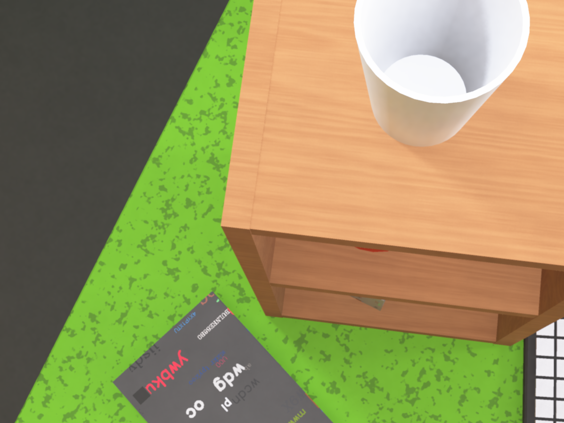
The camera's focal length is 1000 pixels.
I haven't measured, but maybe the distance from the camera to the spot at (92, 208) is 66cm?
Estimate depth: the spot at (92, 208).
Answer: The scene depth at the spot at (92, 208) is 166.7cm.
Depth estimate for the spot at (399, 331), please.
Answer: The spot at (399, 331) has a depth from the camera of 96.2cm.
